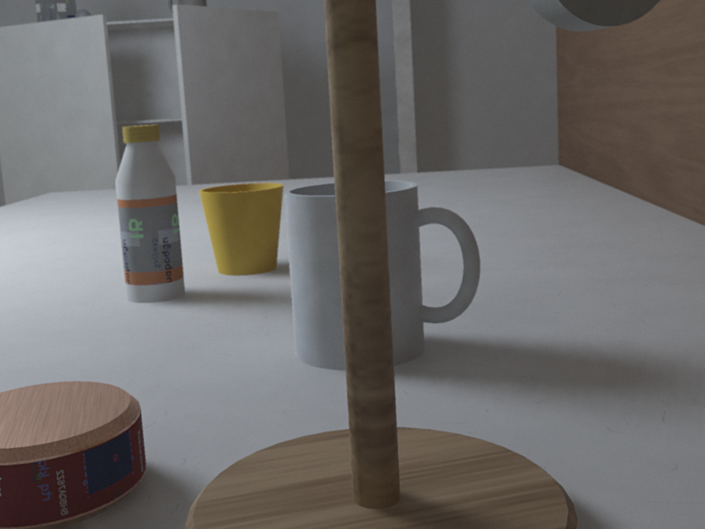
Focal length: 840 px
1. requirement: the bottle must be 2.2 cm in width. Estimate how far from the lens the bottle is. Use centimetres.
69.2 cm
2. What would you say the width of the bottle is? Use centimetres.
4.8 cm
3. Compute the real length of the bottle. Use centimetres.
14.6 cm
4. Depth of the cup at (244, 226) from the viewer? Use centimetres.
77.5 cm
